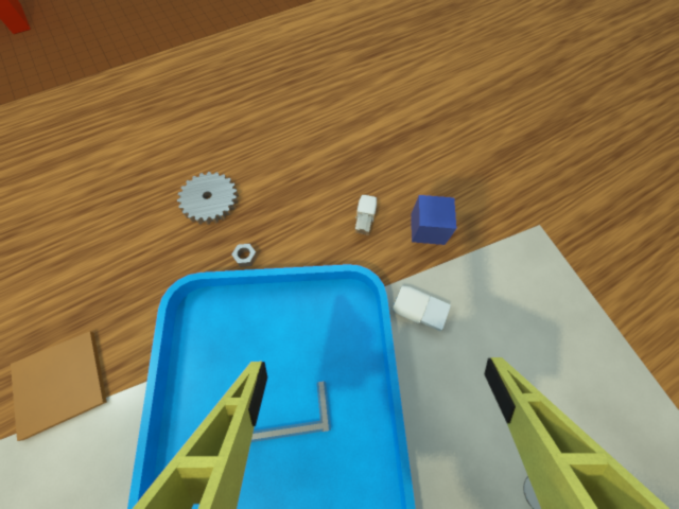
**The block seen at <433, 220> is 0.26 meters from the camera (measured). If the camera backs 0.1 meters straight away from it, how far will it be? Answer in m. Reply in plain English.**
That would be 0.36 meters.

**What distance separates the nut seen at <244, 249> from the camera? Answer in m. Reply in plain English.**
The scene depth at the nut seen at <244, 249> is 0.272 meters.

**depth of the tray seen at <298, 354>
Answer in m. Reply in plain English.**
Along the camera's viewing axis, the tray seen at <298, 354> is 0.24 meters out.

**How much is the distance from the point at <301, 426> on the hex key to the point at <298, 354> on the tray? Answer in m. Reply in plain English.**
In the real scene, the point at <301, 426> on the hex key and the point at <298, 354> on the tray are separated by 0.046 meters, point to point.

